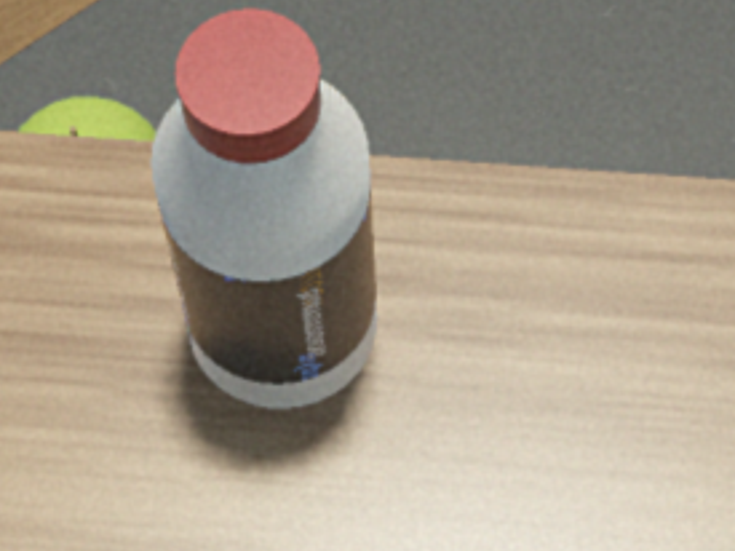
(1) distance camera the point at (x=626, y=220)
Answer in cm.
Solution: It's 61.7 cm away.
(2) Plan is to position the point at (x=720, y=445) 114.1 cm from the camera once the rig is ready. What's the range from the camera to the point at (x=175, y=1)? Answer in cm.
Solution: I'd say 91.2 cm.
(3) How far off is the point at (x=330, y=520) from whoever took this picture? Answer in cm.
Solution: Somewhere near 58.3 cm.
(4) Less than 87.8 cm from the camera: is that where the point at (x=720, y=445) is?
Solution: Yep.
